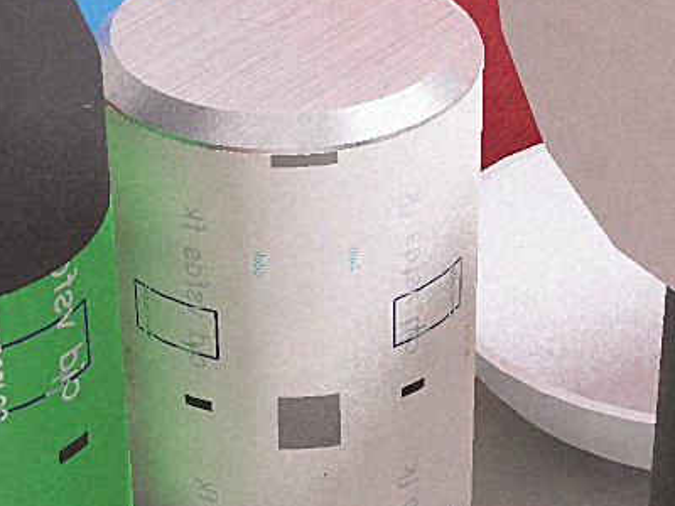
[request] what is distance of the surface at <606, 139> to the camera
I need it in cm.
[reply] 27.5 centimeters
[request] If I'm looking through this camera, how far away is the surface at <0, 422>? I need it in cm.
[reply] 35.9 centimeters
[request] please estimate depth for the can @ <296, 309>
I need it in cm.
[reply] 39.2 centimeters
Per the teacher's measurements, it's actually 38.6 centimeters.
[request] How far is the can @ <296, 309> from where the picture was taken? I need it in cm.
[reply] 38.6 centimeters
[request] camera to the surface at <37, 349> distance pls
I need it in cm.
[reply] 35.1 centimeters
